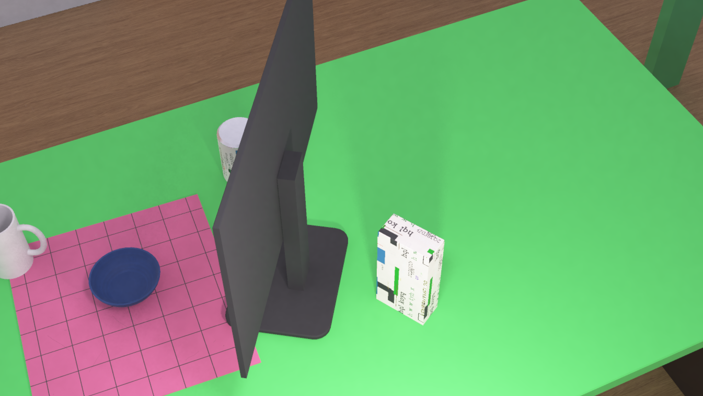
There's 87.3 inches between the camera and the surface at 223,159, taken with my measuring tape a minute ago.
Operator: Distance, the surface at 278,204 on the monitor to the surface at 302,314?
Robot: ~11.9 inches
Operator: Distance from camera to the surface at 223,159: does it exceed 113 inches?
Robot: nope
